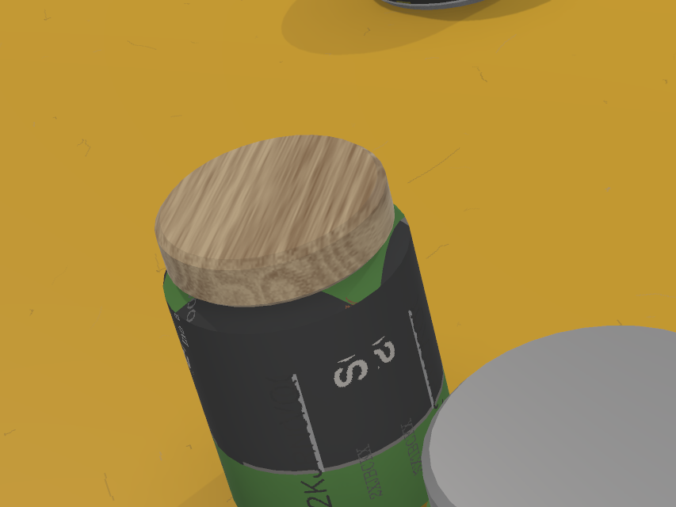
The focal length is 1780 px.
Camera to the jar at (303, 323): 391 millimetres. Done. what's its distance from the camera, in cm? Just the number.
39.1
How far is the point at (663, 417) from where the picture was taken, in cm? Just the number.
30.1
